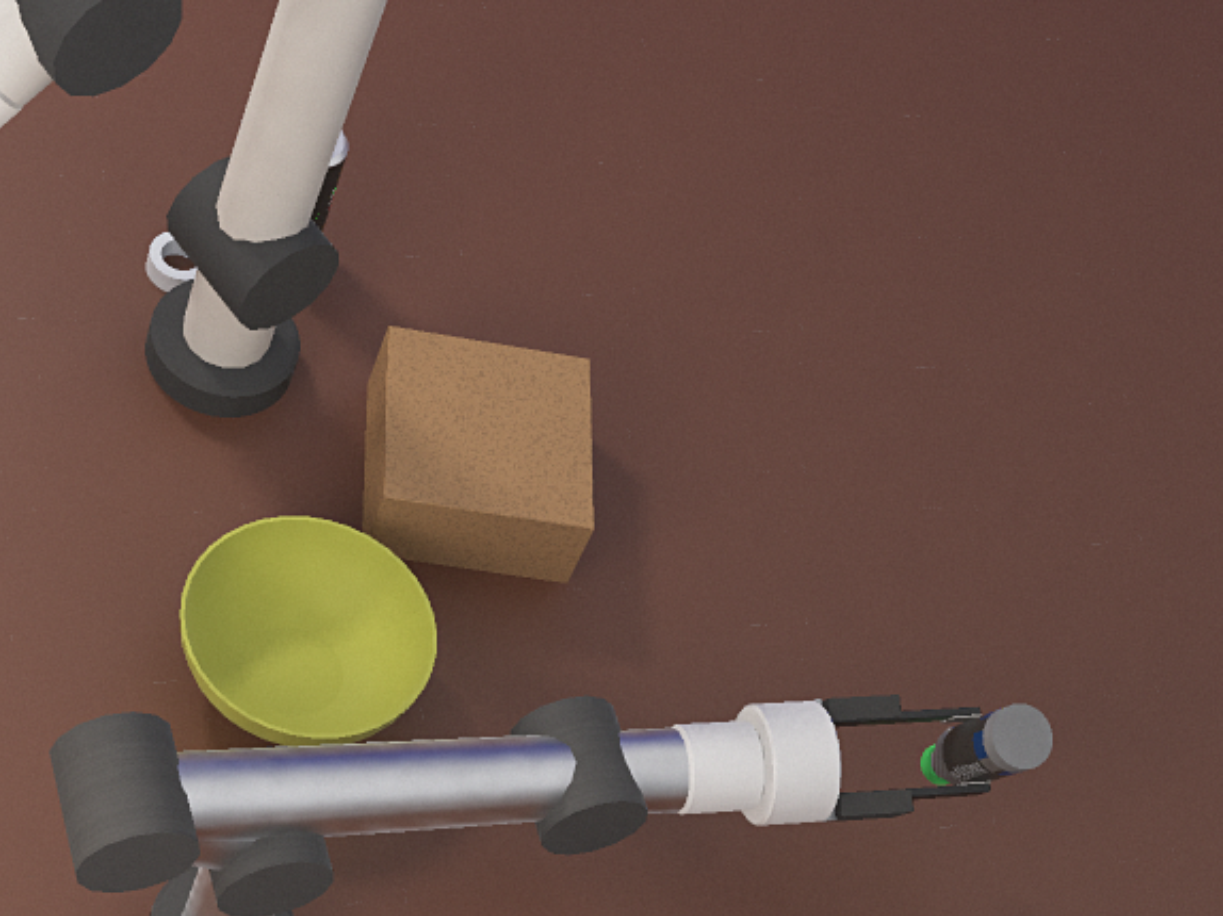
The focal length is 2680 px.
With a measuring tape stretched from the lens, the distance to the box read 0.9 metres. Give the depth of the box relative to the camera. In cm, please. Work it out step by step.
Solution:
Depth: about 90.0 cm (given)
Answer: 90.0 cm
